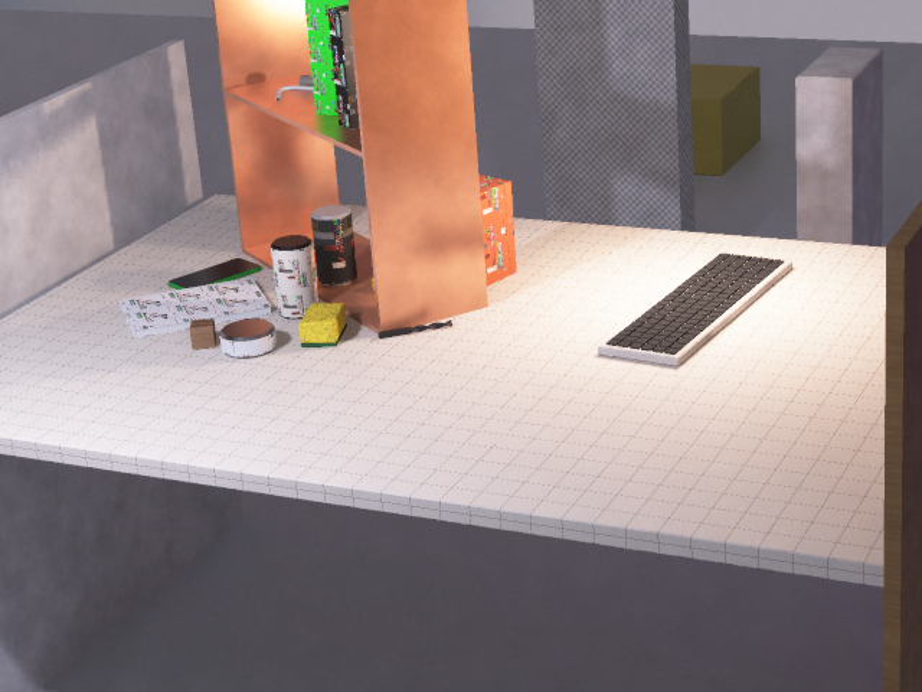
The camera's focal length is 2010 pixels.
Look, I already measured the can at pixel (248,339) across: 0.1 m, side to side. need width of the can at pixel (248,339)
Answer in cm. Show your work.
Real span ≈ 10.0 cm (as stated)
No estimate is needed, so the answer is 10.0 cm.
